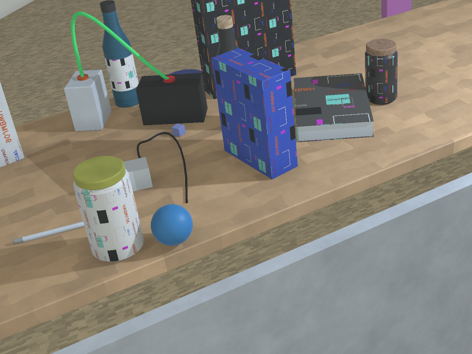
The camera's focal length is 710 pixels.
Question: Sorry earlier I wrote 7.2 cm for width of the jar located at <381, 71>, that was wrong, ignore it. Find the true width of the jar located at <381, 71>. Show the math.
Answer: Distance ≈ 147.7 cm
Endpoints: (365, 71), (397, 71)
Size in pixels = 397 - 365 = 32 px
Actual size = distance × size in pixels / focal length = 147.7 × 32 / 710 = 6.7 cm
